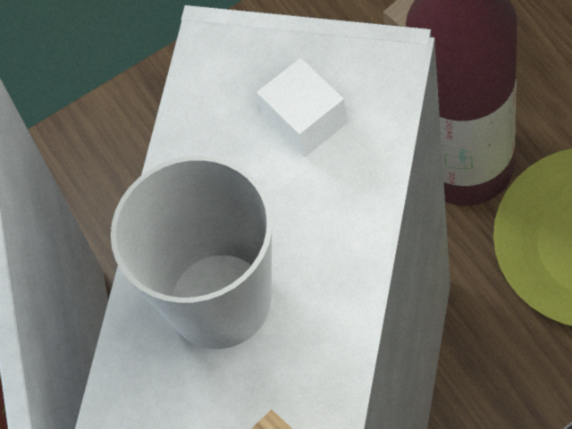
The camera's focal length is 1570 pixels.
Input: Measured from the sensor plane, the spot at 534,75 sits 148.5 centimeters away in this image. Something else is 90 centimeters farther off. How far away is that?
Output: 238.5 centimeters
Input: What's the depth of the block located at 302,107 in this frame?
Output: approximately 99.3 centimeters
